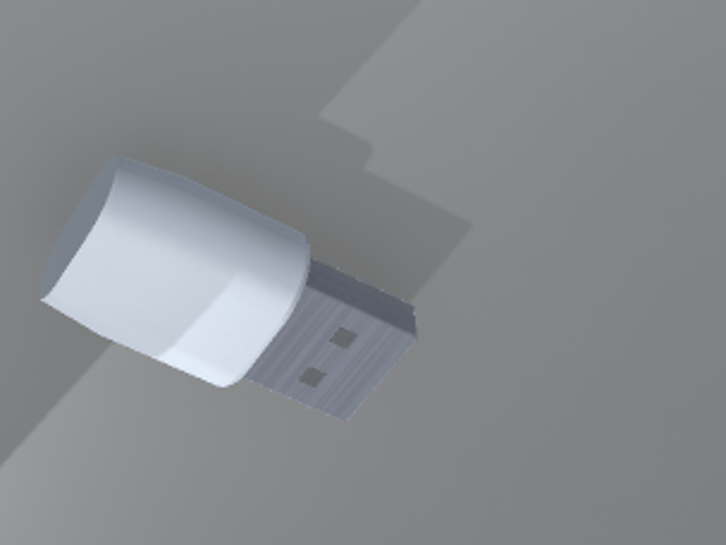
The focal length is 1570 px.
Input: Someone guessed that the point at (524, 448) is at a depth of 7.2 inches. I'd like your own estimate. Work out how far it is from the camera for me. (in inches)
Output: About 6.2 inches.
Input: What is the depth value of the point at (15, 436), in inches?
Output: About 6 inches.
